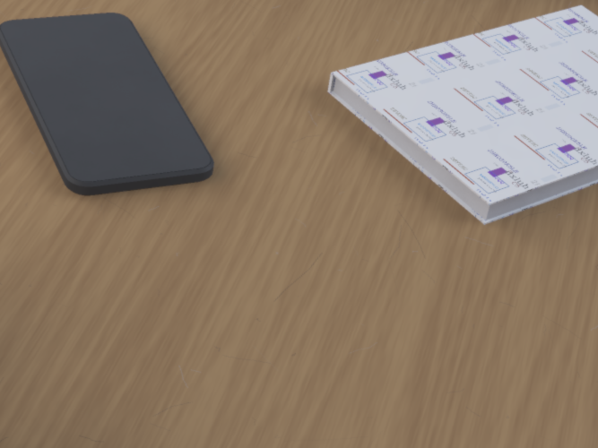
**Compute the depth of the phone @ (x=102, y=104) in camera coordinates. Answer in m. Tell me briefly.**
I'd say 0.809m.

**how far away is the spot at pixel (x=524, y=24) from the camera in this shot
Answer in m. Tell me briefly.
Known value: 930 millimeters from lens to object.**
The camera is 0.93m from the spot at pixel (x=524, y=24).

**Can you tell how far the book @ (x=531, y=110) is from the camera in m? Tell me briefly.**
The depth is 0.852m.

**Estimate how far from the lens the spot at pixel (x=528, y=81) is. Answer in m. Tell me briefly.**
That's 0.877m.

